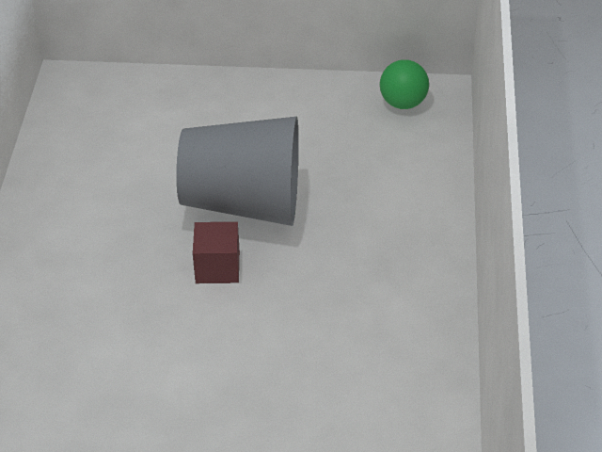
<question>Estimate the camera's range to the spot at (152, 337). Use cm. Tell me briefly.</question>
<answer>The spot at (152, 337) sits 100.6 cm from the camera.</answer>
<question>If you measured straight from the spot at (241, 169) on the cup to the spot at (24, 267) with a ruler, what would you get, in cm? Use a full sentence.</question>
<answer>A straight line from the spot at (241, 169) on the cup to the spot at (24, 267) would be 18.7 cm long.</answer>
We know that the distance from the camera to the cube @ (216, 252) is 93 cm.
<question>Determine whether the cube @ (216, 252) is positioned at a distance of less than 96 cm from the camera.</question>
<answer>yes</answer>
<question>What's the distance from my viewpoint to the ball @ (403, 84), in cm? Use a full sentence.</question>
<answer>Seen from the camera, the ball @ (403, 84) lies at a depth of 105.3 cm.</answer>
